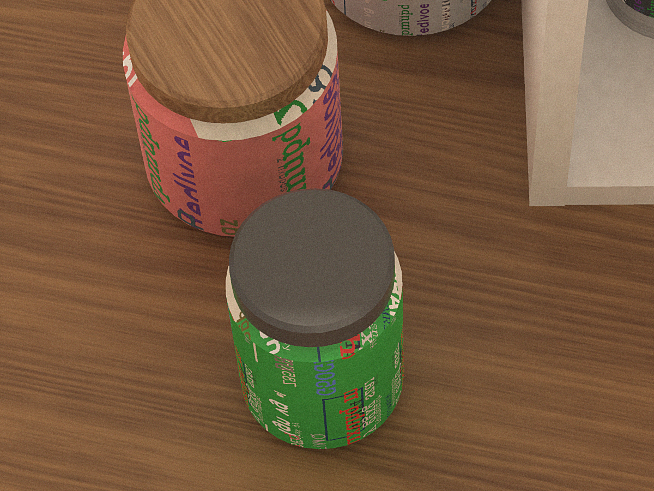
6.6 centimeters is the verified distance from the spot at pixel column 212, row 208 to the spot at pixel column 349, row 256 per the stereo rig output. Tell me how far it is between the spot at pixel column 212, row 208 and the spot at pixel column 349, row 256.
6.6 centimeters
